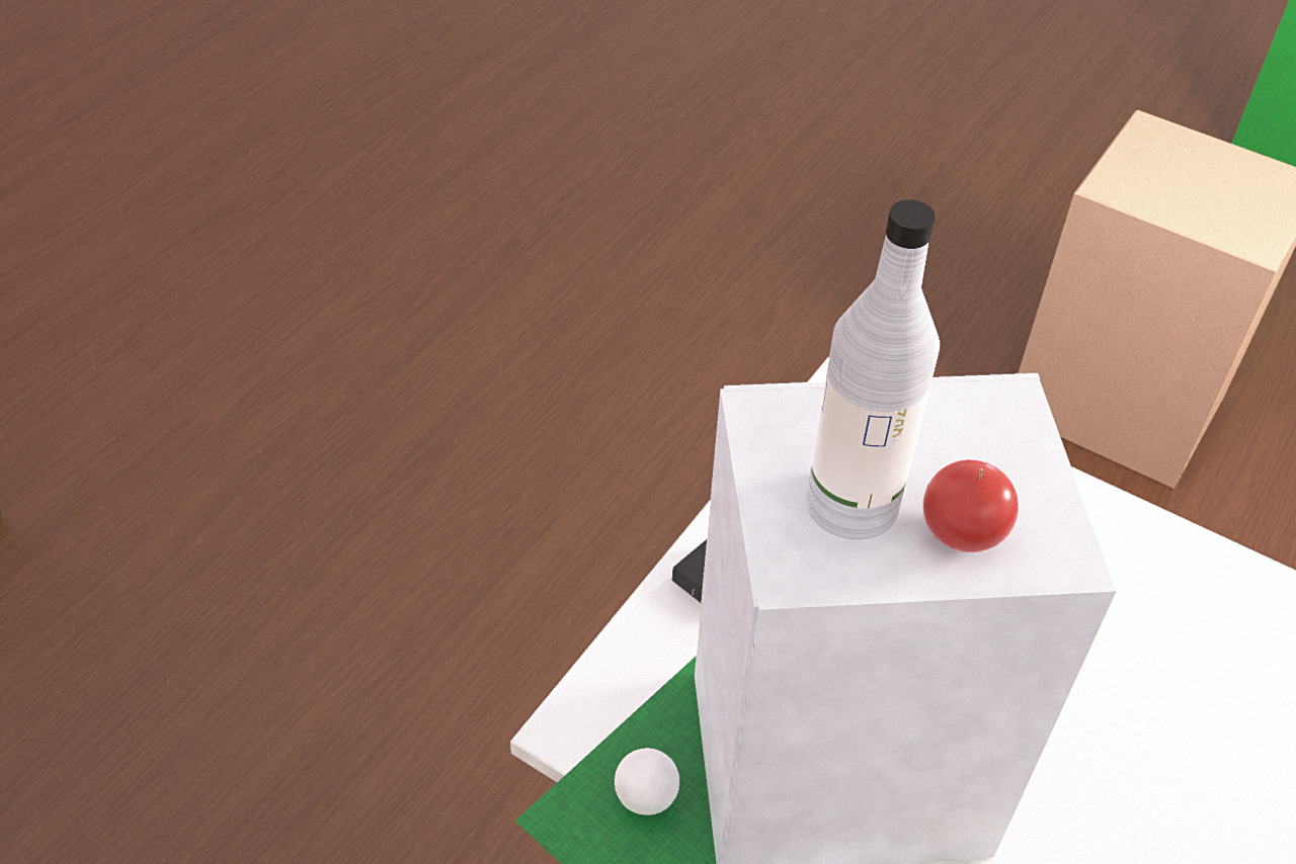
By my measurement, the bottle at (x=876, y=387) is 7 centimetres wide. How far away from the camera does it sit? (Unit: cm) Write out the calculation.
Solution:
Physical size = 7.0 cm, as given
Edge pixels: (829, 356), (930, 381)
Size in pixels = √((930 - 829)² + (381 - 356)²) = 104 px
Focal length ≈ 1430 px
Distance = focal length × physical size / size in pixels = 1430 × 7.0 / 104 = 96.2 cm
